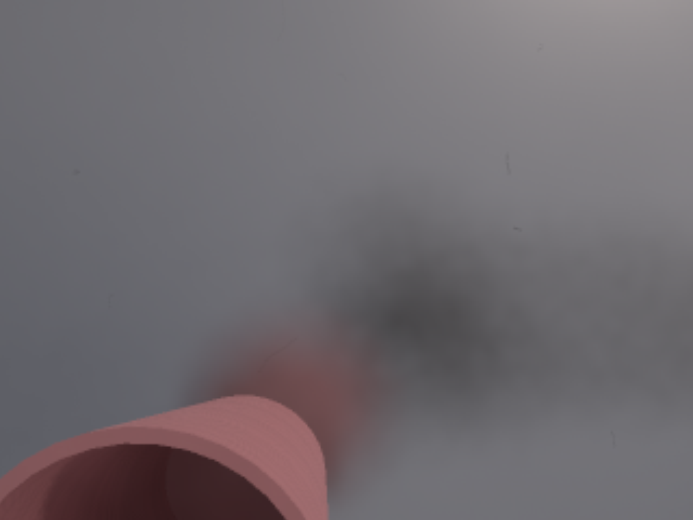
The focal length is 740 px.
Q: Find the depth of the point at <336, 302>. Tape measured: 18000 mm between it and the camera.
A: Roughly 225 mm. The 18000 mm figure must have the wrong number or unit.
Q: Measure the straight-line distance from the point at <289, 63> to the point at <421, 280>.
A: Straight line: 76 mm.
